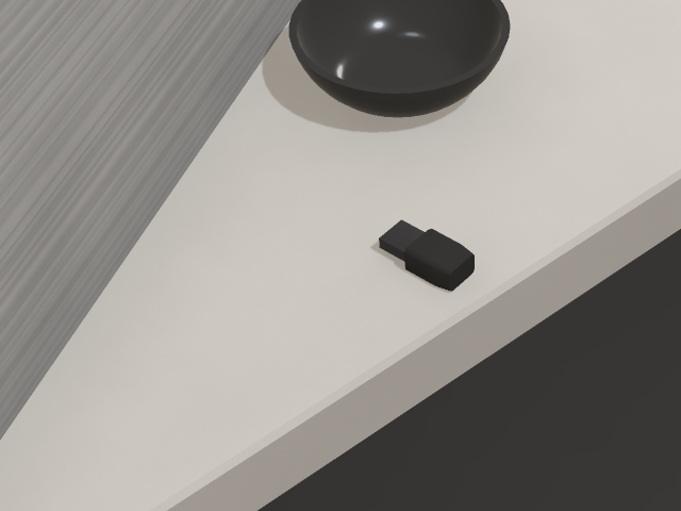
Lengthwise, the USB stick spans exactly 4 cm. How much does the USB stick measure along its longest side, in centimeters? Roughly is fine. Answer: The stated value is 4 cm.
